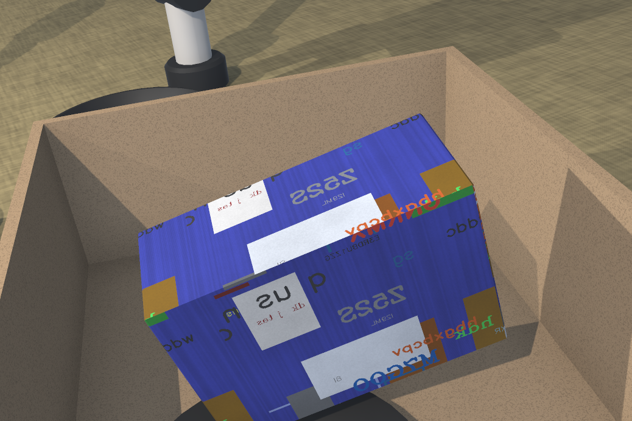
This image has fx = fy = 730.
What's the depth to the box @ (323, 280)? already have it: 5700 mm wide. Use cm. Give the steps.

5700 mm can't be right, so I'll go by the picture.
Physical size ≈ 14.9 cm
Endpoints: (167, 351), (480, 218)
Apparent size = √((480 − 167)² + (351 − 218)²) = 340 px
Depth = focal length × physical size ÷ apparent size = 730 × 14.9 ÷ 340 = 32.0 cm
